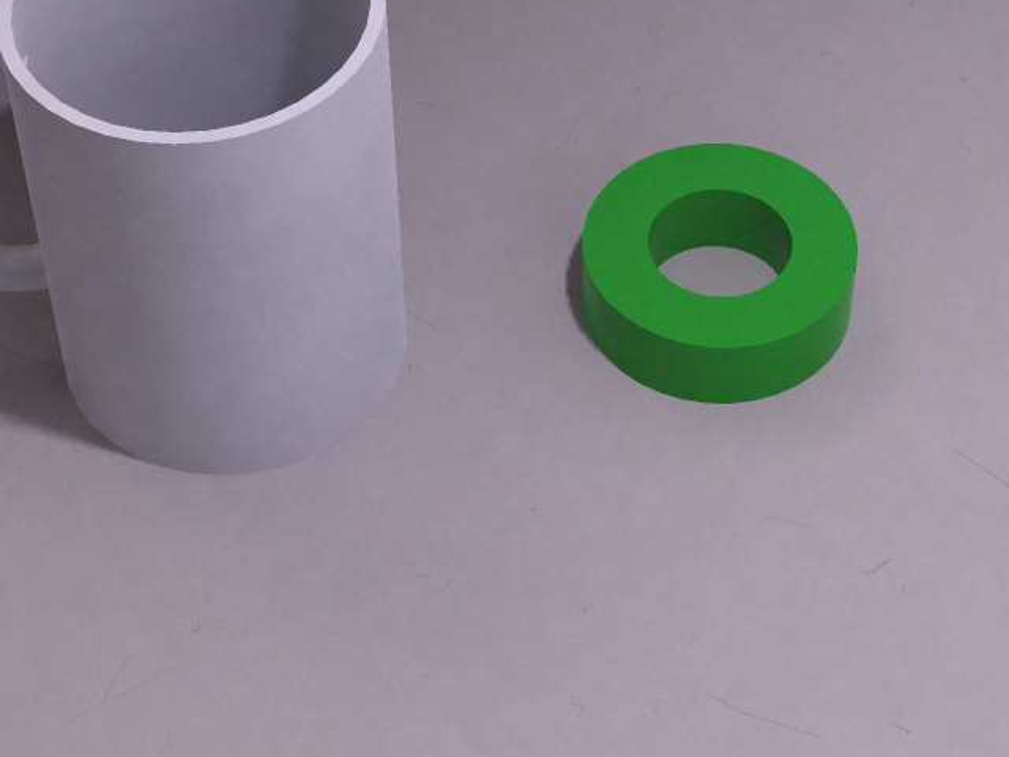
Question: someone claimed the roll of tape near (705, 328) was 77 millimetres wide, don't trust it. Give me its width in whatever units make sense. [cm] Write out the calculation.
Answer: Distance ≈ 62.0 cm
Opposite edges: (582, 273), (855, 273)
Apparent size = 855 - 582 = 273 px
Focal length ≈ 2840 px
Real size = distance * apparent size / focal length = 62.0 * 273 / 2840 = 6.0 cm
